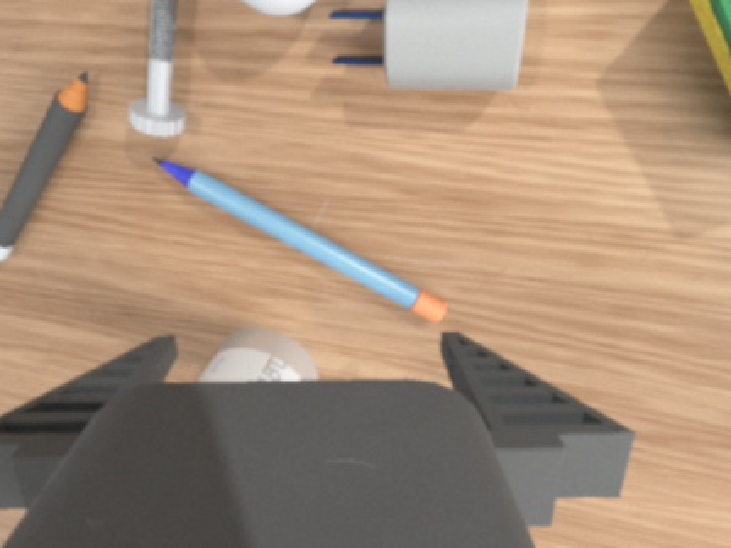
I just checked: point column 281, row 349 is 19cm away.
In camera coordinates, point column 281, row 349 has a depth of 19cm.
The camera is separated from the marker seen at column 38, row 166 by 16.3cm.
